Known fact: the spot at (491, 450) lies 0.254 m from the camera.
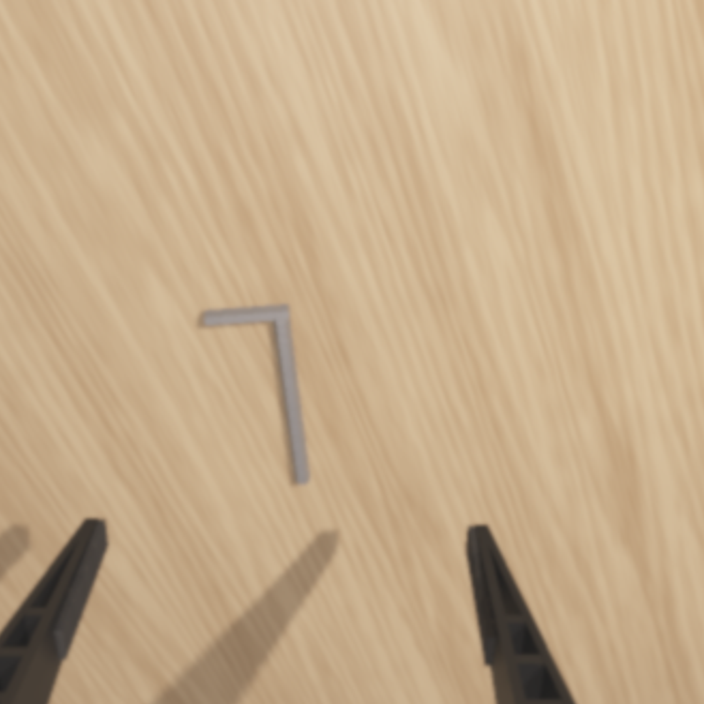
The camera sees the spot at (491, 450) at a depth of 0.254 m.
